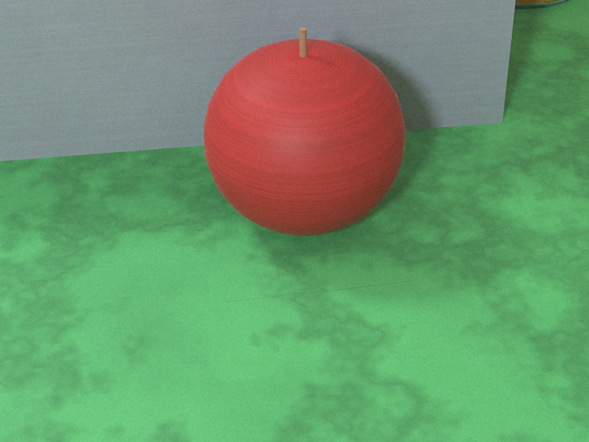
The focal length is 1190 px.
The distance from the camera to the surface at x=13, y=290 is 16.1 in.
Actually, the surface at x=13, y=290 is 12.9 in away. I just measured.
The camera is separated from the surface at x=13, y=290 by 12.9 in.
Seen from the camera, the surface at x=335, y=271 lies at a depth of 13.1 in.
